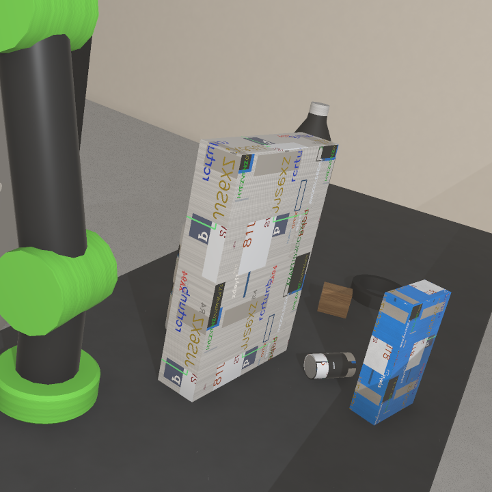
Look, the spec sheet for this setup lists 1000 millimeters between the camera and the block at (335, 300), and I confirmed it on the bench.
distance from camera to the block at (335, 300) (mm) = 1000
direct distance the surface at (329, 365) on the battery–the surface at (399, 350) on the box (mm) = 119
